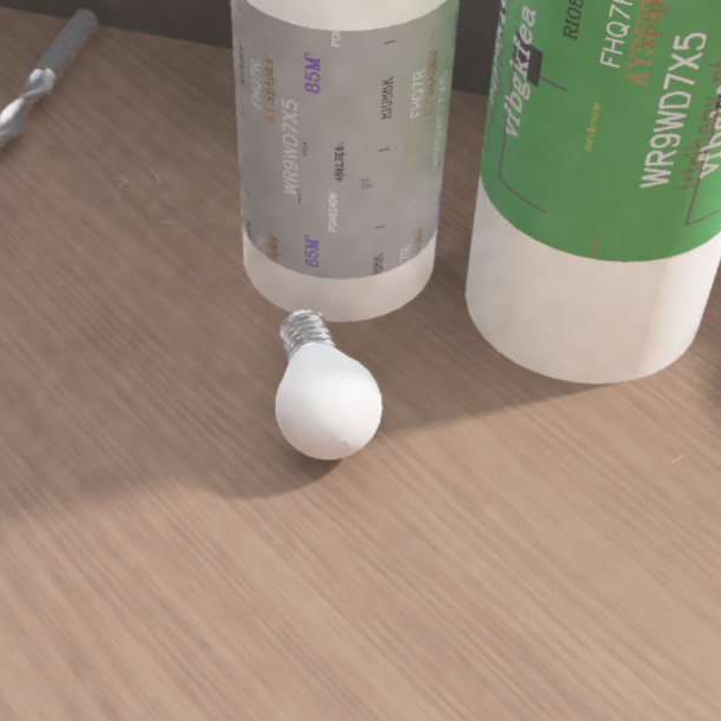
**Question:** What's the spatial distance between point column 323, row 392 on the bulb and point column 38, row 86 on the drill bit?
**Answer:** about 6.5 in

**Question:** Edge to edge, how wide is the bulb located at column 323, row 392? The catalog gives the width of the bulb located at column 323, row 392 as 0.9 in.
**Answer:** 0.9 in

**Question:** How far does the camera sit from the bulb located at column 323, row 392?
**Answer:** about 12.1 in

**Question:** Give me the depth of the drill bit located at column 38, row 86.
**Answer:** about 16.4 in

